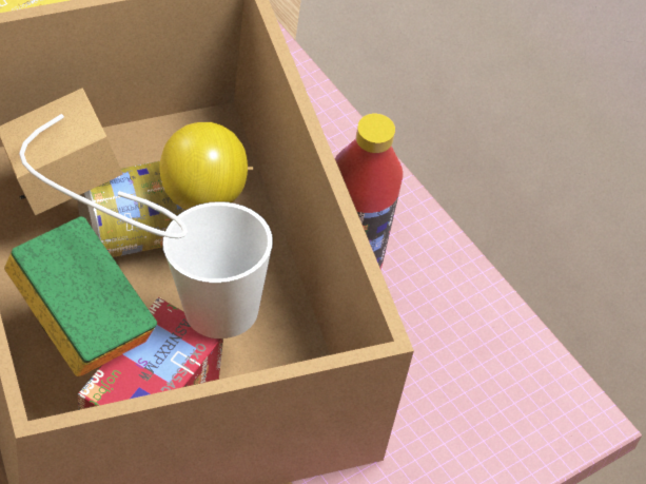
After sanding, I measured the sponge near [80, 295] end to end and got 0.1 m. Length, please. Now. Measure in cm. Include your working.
Real span = 10.0 cm (as stated)
There's nothing to calculate: the length is 10.0 cm.
